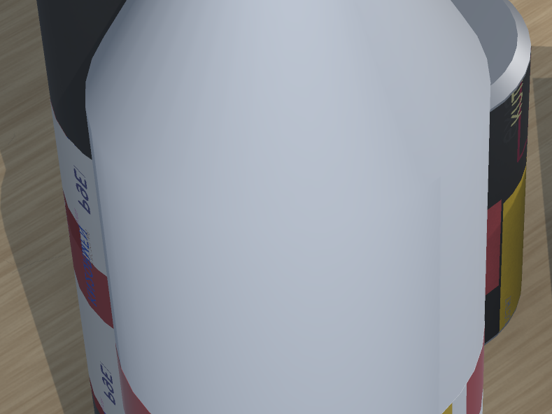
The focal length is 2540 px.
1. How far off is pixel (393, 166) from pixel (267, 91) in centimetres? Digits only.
3.1
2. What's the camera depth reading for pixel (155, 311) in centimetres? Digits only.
55.7
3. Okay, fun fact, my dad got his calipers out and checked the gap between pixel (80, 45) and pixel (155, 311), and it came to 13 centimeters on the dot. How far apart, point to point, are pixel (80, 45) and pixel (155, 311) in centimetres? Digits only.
13
